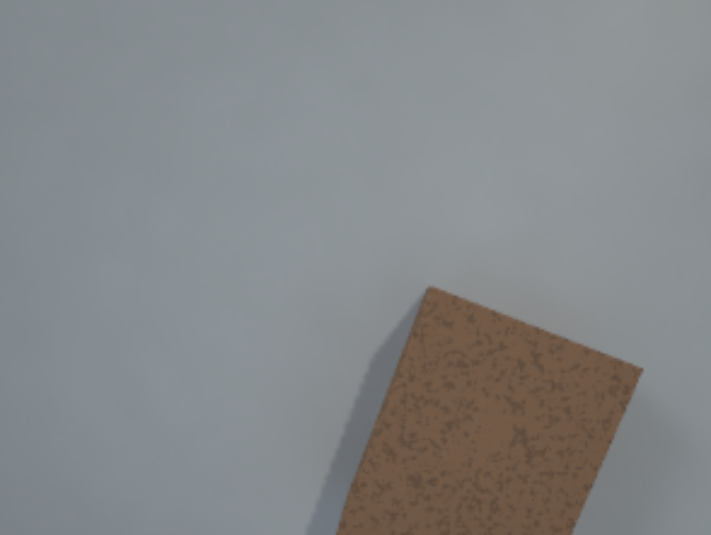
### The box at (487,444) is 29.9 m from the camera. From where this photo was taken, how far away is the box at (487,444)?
Roughly 29.9 cm. The 29.9 m figure must have the wrong number or unit.

